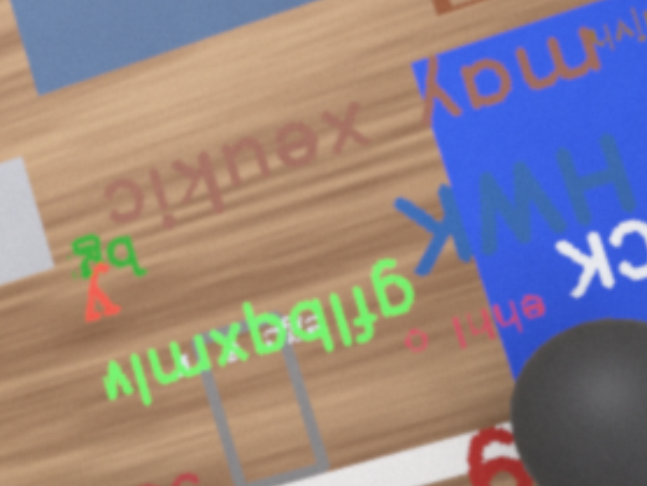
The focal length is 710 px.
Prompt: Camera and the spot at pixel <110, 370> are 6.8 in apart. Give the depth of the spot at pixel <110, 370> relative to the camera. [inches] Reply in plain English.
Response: That's 6.8 in.

